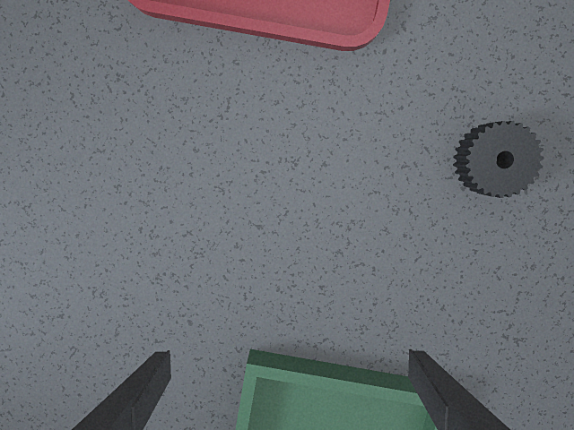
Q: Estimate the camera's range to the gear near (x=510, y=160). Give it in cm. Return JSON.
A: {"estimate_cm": 22.3}
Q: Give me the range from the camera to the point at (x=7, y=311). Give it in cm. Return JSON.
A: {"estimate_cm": 26.1}
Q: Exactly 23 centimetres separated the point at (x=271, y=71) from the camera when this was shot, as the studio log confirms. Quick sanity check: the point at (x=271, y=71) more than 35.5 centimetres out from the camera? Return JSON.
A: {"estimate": false}
